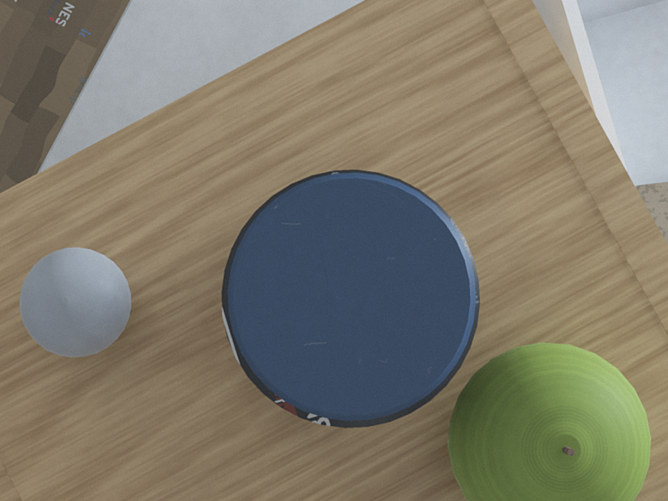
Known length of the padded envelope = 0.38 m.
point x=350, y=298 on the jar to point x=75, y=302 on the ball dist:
0.125 m.
